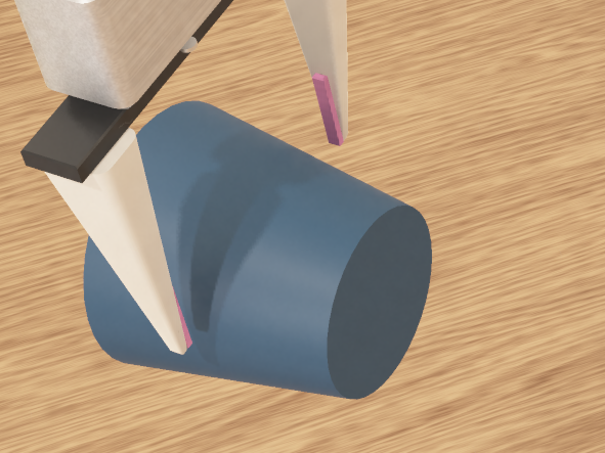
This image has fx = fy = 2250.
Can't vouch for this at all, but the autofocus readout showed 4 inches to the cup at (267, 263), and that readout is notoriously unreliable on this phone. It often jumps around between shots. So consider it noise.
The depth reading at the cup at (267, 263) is 25 inches.
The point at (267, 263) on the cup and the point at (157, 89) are 3 inches apart.
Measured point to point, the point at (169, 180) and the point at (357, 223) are 2 inches apart.
